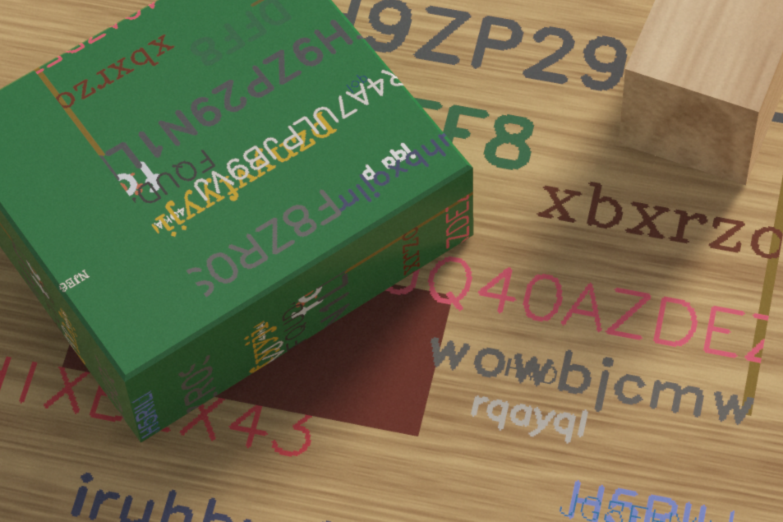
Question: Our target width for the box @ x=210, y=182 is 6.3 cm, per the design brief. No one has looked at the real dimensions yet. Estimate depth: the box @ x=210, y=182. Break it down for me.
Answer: Physical span ~ 8.5 cm
Endpoints: (30, 289), (387, 66)
Span in pixels = sqrt((387 - 30)**2 + (289 - 66)**2) = 421 px
Focal length ~ 2520 px
Depth = focal length * physical span / span in pixels = 2520 * 8.5 / 421 = 50.9 cm
